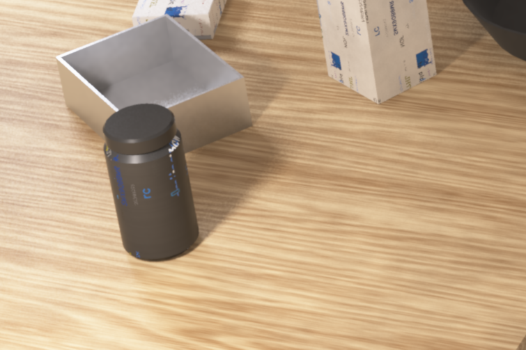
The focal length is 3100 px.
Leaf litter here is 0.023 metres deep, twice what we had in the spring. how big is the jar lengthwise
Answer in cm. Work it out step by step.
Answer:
Distance from the camera: about 253.7 cm
Endpoints: (134, 104), (165, 258)
Size in pixels = sqrt((165 - 134)^2 + (258 - 104)^2) = 157 px
Real size = distance from the camera * size in pixels / focal length = 253.7 * 157 / 3100 = 12.8 cm
